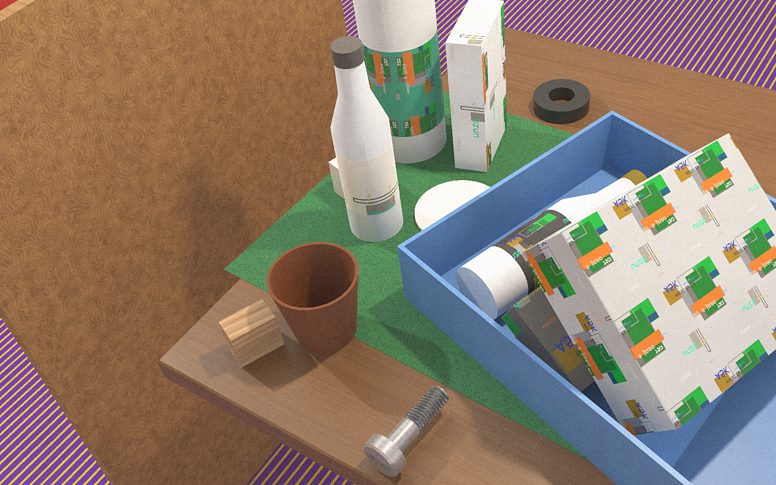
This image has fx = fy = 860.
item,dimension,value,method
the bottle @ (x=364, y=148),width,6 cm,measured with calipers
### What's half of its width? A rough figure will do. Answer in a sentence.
Going by the figure you gave, it's 3 cm.

